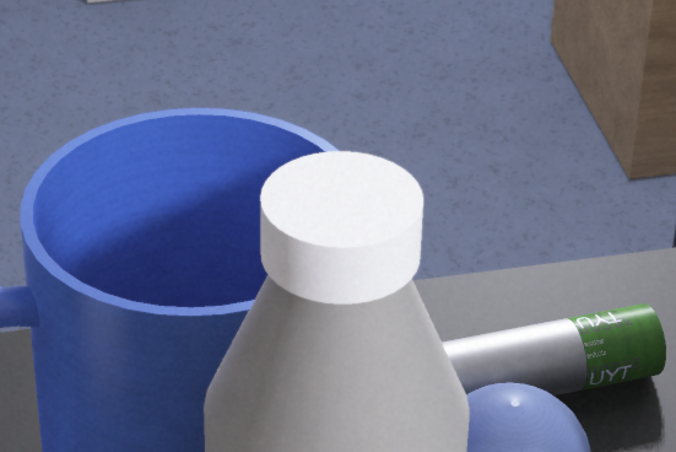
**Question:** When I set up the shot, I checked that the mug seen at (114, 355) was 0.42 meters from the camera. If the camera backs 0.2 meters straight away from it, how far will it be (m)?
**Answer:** It works out to 0.62 meters.

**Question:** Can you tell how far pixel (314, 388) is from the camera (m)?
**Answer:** It's 0.343 meters away.

